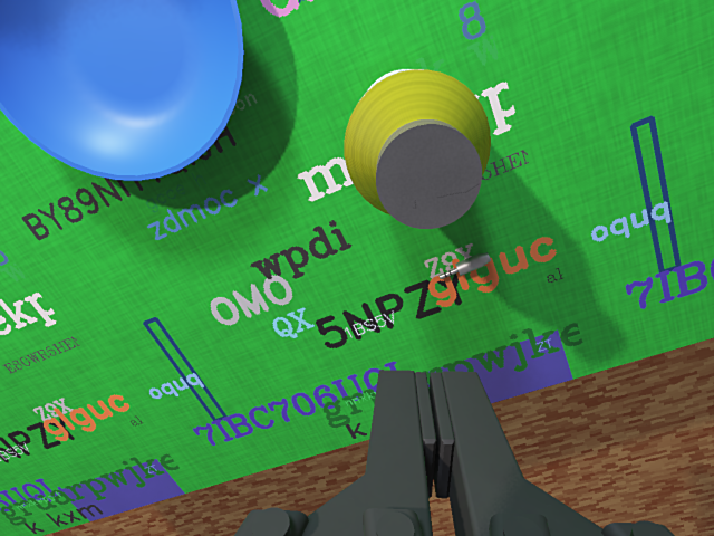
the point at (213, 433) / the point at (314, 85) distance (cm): 30.6
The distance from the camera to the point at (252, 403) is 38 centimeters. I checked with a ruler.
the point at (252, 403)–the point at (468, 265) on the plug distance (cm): 21.7
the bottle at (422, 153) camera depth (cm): 12.3
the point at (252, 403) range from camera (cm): 38
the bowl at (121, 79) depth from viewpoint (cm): 27.5
